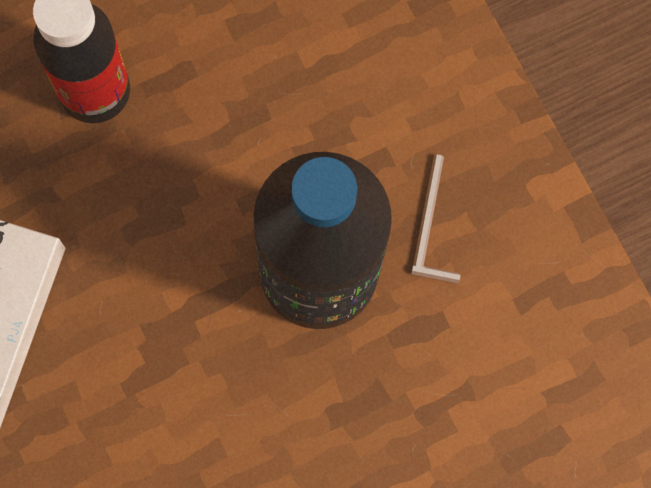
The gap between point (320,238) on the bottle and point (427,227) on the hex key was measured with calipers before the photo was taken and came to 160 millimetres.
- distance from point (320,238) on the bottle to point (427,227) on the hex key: 160 millimetres.
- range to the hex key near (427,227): 813 millimetres.
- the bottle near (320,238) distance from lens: 665 millimetres.
